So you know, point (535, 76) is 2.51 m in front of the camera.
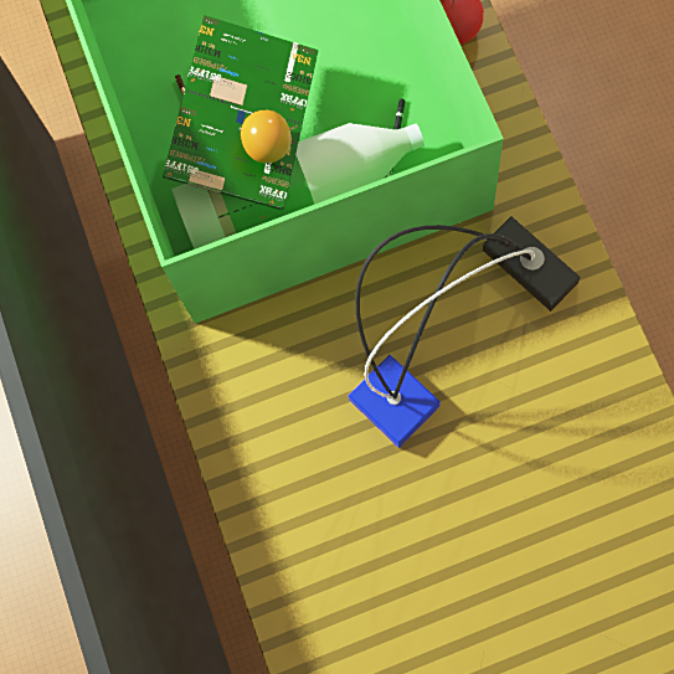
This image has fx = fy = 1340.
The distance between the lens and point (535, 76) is 2.51 m.
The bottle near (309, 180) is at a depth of 1.62 m.
